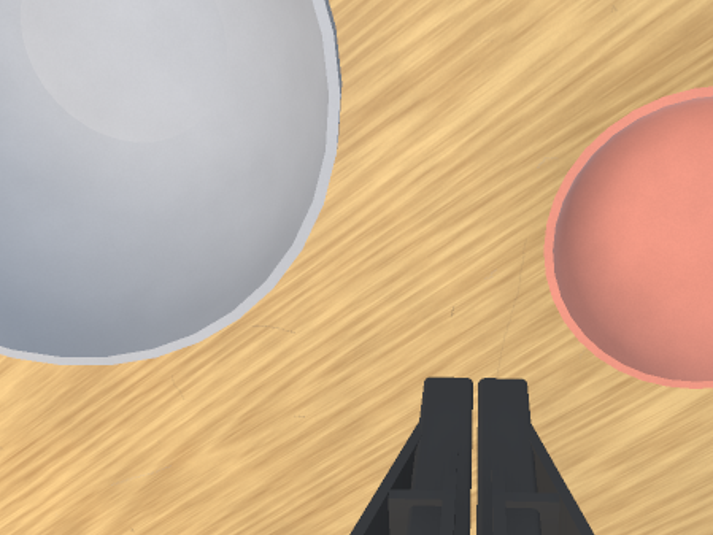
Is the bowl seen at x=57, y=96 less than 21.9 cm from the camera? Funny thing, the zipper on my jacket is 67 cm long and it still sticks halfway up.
no
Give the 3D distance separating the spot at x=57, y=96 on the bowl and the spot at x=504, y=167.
around 16 cm
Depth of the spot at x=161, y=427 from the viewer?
around 34.5 cm
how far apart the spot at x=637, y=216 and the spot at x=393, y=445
around 14.3 cm
